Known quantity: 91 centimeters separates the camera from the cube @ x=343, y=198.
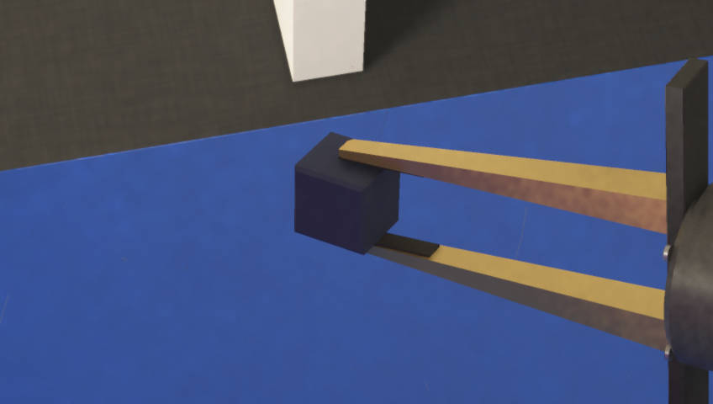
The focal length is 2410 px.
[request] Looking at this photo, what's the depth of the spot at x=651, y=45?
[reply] That's 248.9 centimeters.
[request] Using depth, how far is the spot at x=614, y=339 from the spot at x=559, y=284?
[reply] I get 16.5 centimeters.
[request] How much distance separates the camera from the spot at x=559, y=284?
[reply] That's 89.6 centimeters.
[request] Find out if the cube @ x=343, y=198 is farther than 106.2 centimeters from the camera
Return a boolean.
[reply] False
